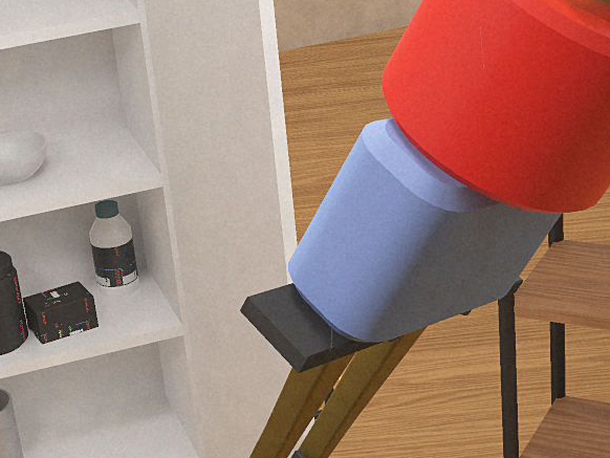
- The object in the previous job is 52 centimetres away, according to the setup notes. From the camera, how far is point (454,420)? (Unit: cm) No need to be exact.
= 248
